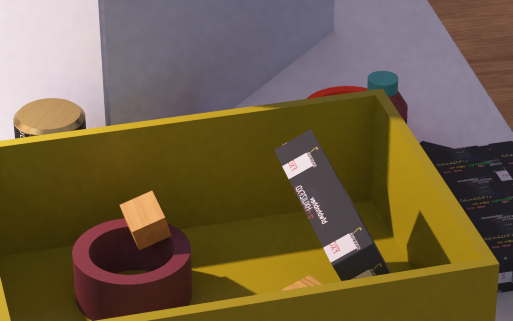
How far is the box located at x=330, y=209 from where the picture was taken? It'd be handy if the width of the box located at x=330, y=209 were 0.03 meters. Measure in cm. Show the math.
Actual span ~ 3.9 cm
Edges: (310, 222), (351, 200)
Apparent span = sqrt((351 - 310)**2 + (222 - 200)**2) = 47 px
Focal length ~ 1770 px
Depth = focal length * actual span / apparent span = 1770 * 3.9 / 47 = 146.9 cm
